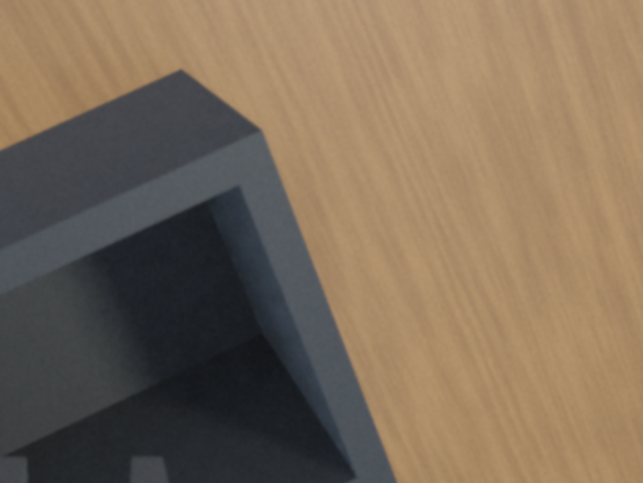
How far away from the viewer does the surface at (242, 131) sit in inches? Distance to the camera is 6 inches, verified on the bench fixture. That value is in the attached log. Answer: 6 inches
